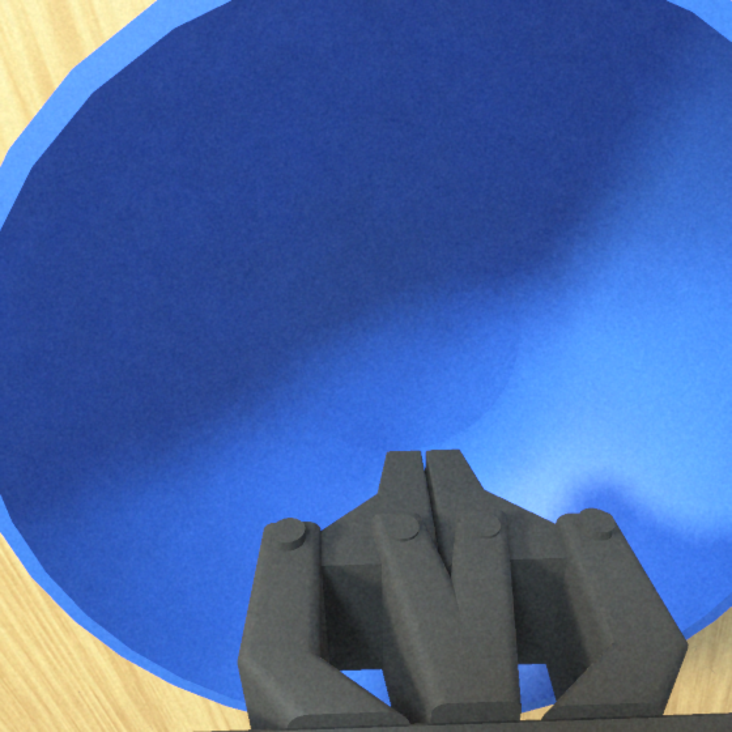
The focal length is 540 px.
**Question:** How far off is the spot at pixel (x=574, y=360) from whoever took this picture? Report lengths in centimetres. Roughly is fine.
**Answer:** approximately 13 cm

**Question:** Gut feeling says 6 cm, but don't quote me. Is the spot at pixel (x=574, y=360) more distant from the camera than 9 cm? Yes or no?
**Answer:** yes

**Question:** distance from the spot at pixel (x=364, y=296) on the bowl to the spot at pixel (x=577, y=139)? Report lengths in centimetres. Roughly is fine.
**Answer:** approximately 5 cm

